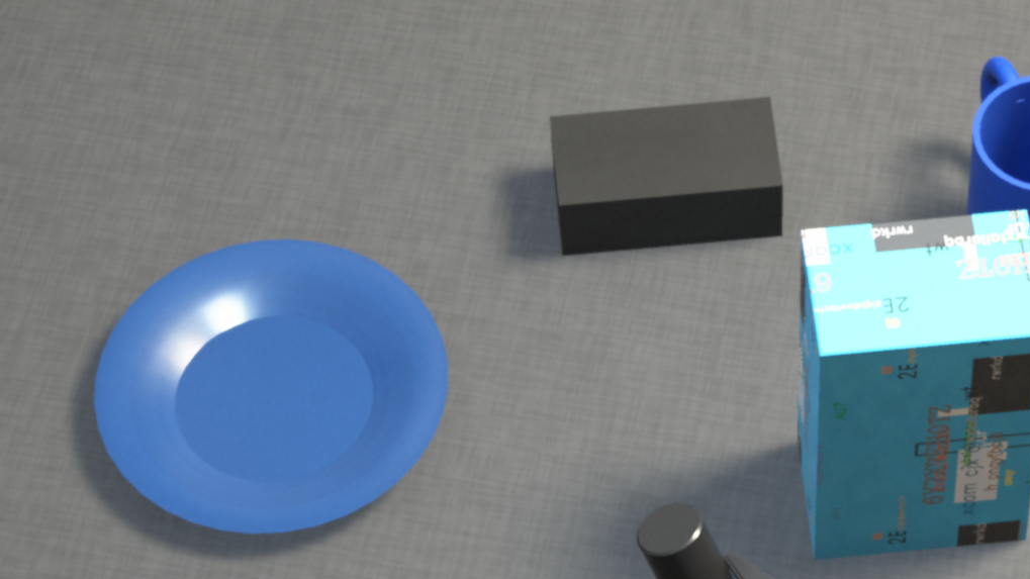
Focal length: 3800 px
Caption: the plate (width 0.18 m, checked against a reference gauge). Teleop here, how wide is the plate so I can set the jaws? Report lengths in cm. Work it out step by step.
Actual size = 18.0 cm (your figure)
No estimate is needed, so the answer is 18.0 cm.
